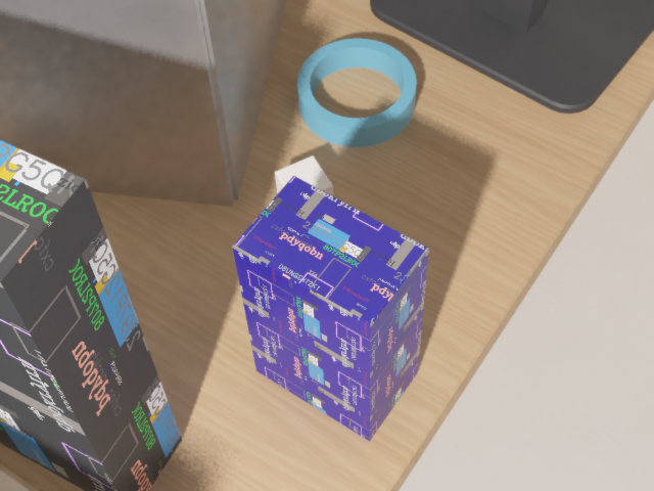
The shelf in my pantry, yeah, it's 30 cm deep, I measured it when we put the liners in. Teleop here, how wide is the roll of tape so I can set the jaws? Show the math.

Distance: about 84.6 cm
Edges: (298, 93), (415, 93)
Apparent size = 415 - 298 = 117 px
Focal length: about 1060 px
Actual size = distance * apparent size / focal length = 84.6 * 117 / 1060 = 9.3 cm
